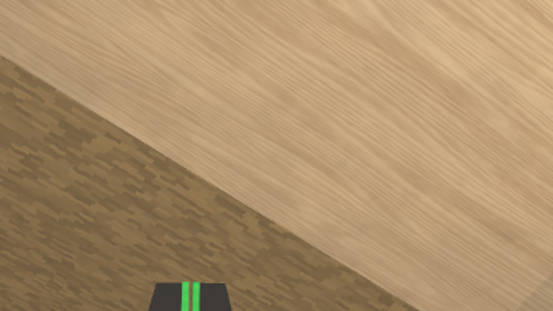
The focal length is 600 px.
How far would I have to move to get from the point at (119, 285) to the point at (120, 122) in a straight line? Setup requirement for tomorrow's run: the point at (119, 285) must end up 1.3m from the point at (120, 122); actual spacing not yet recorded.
1.446m.
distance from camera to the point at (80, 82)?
0.457m.
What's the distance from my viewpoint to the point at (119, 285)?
1.815m.
